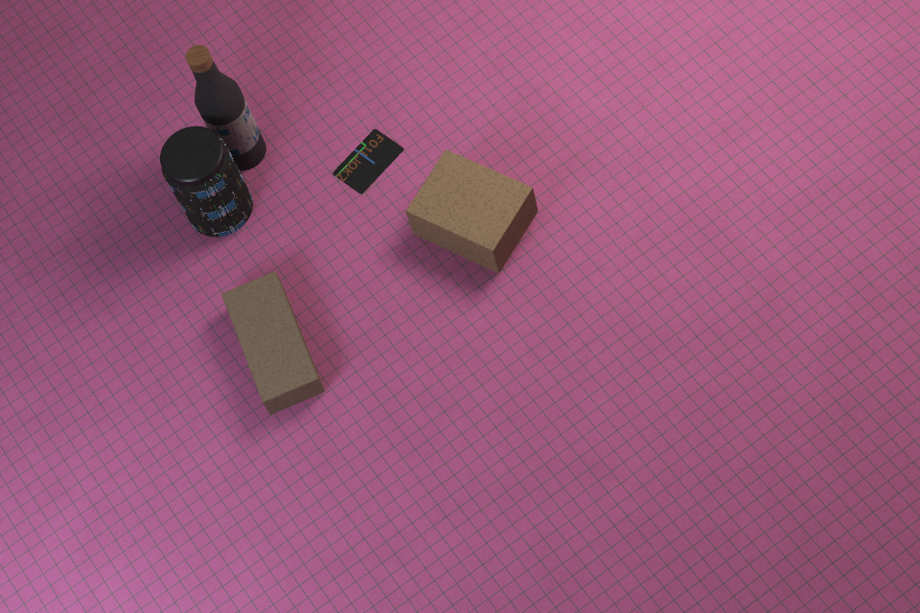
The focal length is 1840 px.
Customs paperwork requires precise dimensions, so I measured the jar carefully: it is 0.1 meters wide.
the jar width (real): 0.1 meters.
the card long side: 0.1 meters.
